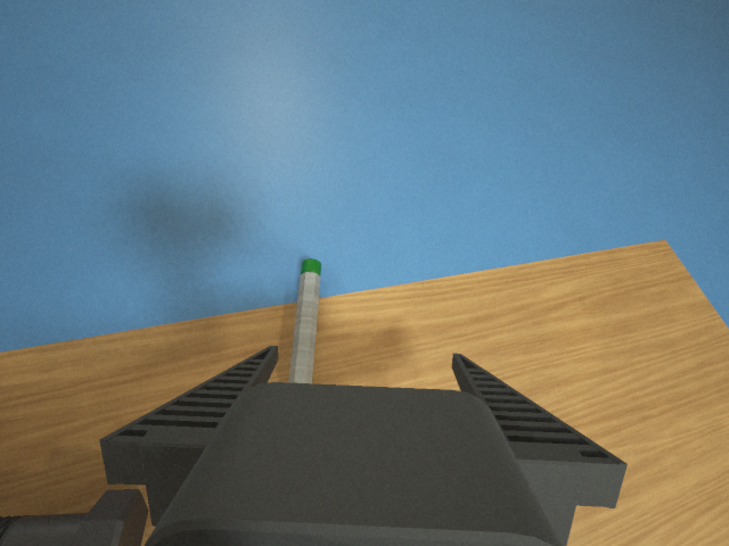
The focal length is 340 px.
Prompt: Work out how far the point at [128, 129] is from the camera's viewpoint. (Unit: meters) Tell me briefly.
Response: Roughly 0.211 m from the viewpoint.

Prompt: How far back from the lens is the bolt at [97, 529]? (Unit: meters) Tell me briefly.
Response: The depth is 0.108 m.

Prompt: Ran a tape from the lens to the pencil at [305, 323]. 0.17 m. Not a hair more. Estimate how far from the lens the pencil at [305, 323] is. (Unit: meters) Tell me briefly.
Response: I'll go with the given 0.17 m.

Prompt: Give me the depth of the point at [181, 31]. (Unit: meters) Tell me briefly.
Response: That's 0.268 m.

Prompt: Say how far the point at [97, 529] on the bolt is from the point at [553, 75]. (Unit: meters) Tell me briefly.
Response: 0.46 m

